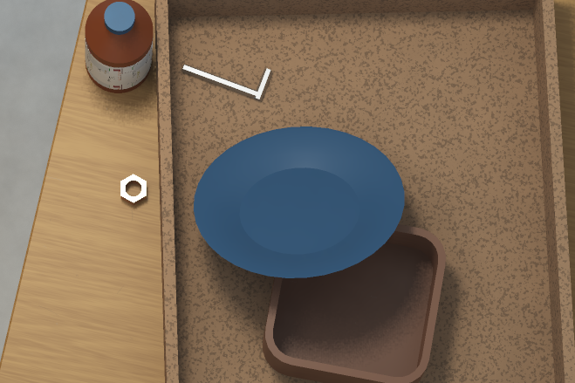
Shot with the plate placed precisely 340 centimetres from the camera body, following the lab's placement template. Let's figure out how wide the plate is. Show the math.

Depth ≈ 340.0 cm, as given
Edges: (194, 202), (403, 202)
Size in the image = 403 - 194 = 209 px
Focal length ≈ 3480 px
Physical size = depth · size in the image / focal length = 340.0 · 209 / 3480 = 20.4 cm
